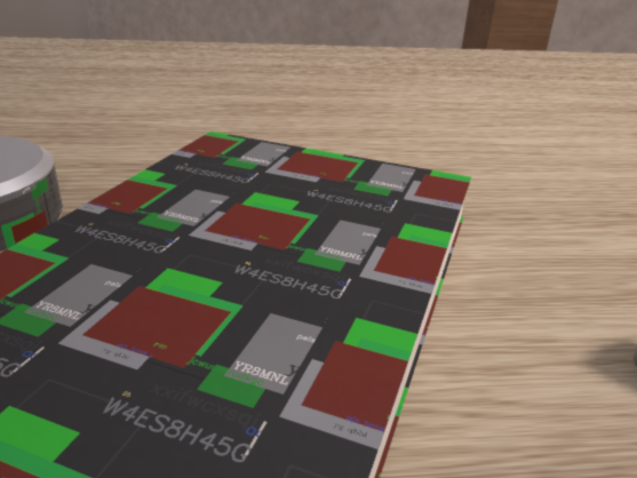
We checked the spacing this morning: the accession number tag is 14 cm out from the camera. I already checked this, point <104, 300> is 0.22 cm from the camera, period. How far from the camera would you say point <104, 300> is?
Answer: That 0.22 cm doesn't fit this picture. I'd estimate 19 cm.
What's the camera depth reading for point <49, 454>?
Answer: 14 cm.
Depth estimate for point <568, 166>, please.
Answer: 39 cm.
